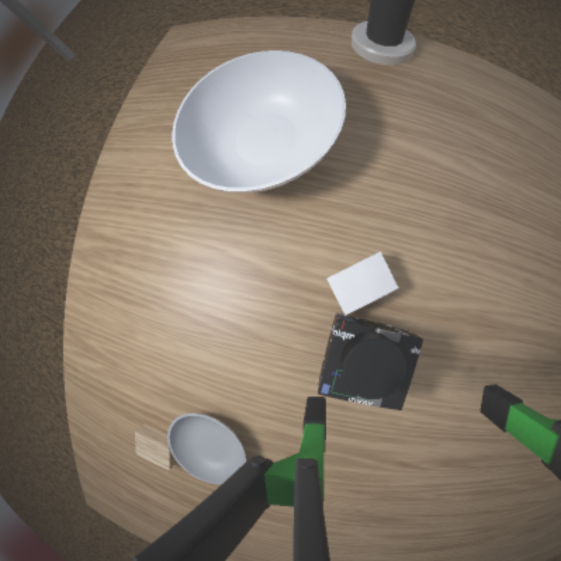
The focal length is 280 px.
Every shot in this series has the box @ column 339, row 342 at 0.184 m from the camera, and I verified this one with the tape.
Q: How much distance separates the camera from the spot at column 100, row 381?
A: The camera is 0.282 m from the spot at column 100, row 381.
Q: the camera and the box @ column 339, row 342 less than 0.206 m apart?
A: Yes
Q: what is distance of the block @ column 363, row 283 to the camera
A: Depth: 0.207 m.
